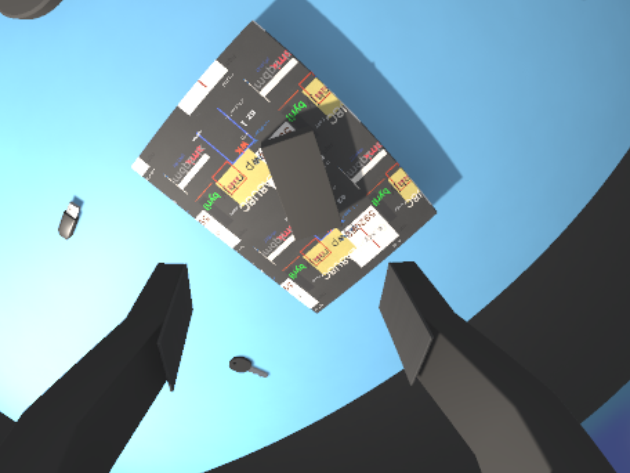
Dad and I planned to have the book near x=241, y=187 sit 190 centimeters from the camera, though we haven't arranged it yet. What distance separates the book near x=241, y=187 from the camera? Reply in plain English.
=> 24.4 centimeters.
